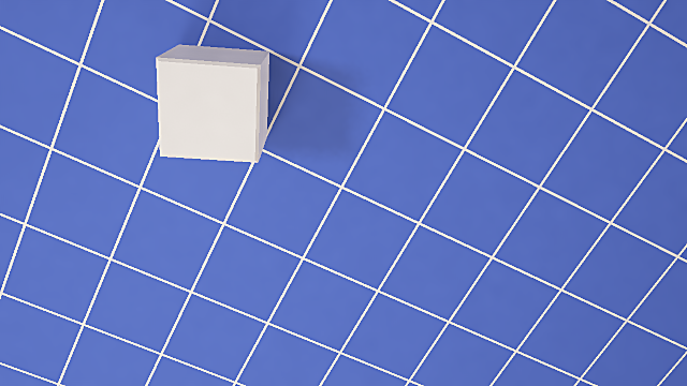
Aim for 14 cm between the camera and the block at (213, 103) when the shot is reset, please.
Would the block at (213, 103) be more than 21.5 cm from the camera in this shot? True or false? True
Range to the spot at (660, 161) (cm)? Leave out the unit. 34.7
